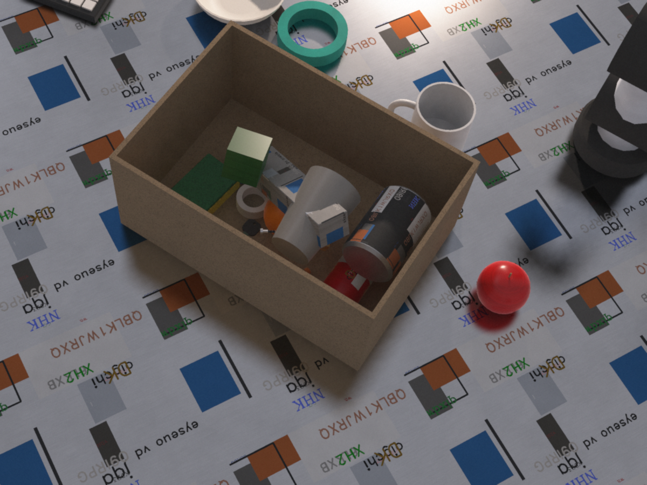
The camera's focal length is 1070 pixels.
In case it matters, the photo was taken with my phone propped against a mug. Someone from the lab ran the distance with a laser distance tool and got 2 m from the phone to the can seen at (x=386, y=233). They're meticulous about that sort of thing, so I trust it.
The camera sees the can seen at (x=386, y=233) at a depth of 2 m.
